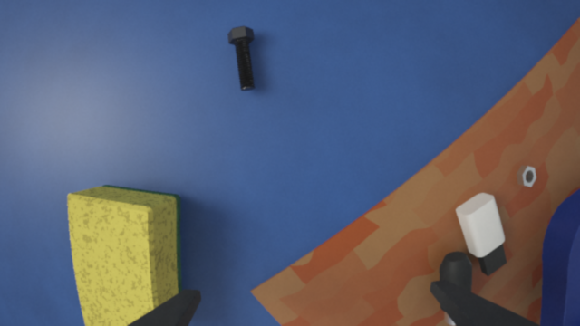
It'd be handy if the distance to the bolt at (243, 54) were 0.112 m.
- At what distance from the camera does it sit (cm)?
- 14.7 cm
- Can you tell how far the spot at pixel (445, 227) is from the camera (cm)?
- 16 cm
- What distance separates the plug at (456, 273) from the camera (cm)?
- 14.2 cm
